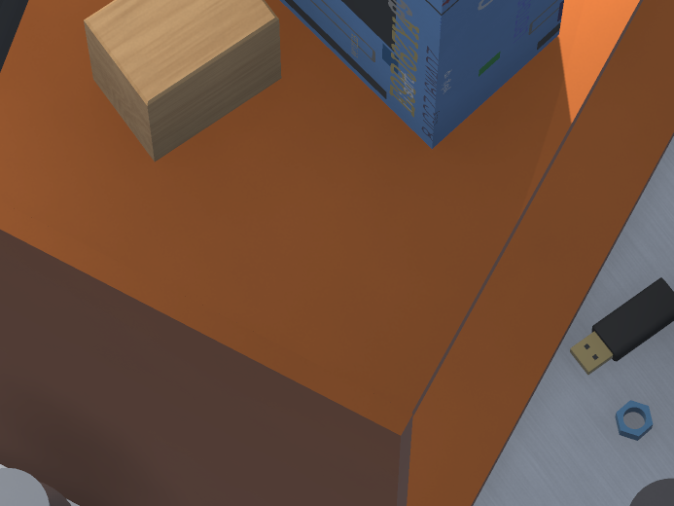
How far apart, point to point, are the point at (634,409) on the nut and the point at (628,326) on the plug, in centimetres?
3 centimeters
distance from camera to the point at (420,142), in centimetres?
115 centimeters
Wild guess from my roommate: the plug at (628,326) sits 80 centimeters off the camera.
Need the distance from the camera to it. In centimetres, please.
146 centimeters
